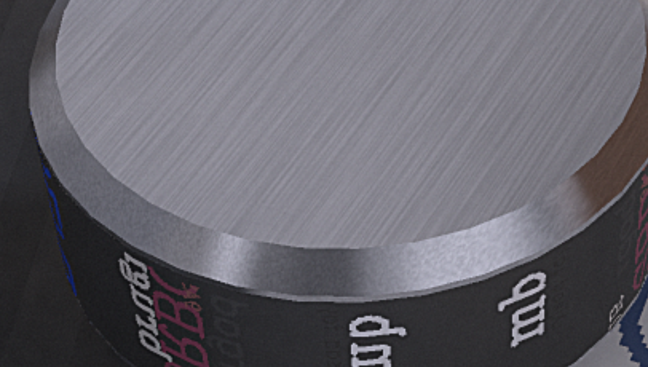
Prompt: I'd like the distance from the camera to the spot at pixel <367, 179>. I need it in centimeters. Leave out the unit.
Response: 24.5

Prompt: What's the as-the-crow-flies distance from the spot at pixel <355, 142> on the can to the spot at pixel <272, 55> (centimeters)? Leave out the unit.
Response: 2

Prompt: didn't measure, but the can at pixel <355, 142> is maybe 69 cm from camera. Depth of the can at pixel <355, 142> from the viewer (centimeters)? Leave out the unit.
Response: 25

